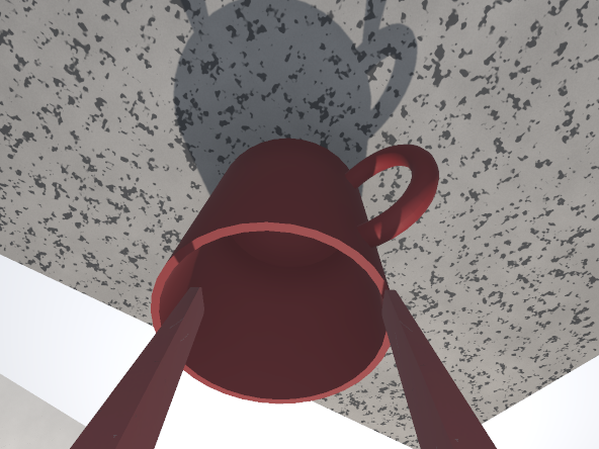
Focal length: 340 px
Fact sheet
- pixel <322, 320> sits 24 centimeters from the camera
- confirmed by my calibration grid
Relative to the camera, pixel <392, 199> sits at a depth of 28 centimeters.
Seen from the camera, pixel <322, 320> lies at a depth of 24 centimeters.
